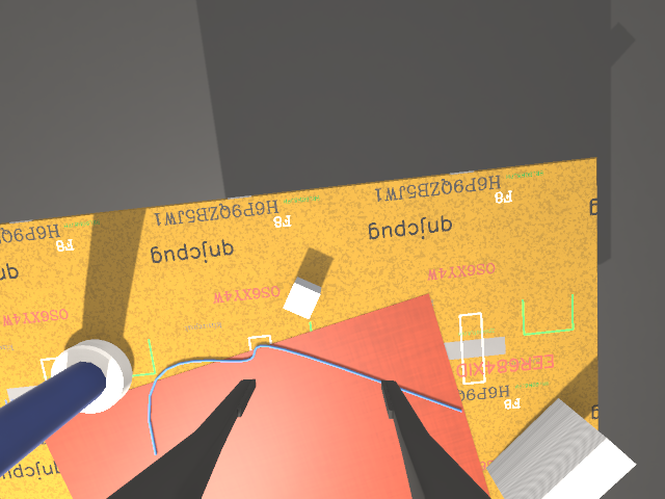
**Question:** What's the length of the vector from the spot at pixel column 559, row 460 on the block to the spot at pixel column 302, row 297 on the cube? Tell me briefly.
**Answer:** My estimate is 351 millimeters.

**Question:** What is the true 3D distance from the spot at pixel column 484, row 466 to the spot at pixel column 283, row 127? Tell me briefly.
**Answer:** Estimated: 1121 millimeters.

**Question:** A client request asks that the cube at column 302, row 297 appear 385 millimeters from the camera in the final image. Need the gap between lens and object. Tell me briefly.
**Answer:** About 361 millimeters from the camera.

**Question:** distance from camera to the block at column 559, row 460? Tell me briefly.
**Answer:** Around 361 millimeters.

